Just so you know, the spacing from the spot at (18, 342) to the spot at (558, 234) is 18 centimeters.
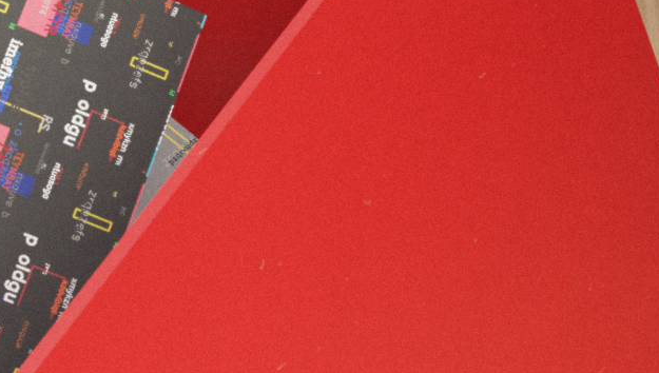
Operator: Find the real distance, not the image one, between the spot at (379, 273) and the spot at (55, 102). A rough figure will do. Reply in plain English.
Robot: A straight line from the spot at (379, 273) to the spot at (55, 102) would be 12 centimeters long.
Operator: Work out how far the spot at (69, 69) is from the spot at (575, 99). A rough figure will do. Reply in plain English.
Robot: Measured point to point, the spot at (69, 69) and the spot at (575, 99) are 16 centimeters apart.
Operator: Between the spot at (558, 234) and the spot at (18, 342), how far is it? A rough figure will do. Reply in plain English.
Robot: The distance from the spot at (18, 342) to the spot at (558, 234) is 18 centimeters.
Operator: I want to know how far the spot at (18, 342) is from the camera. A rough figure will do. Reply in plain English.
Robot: Along the camera's viewing axis, the spot at (18, 342) is 73 centimeters out.
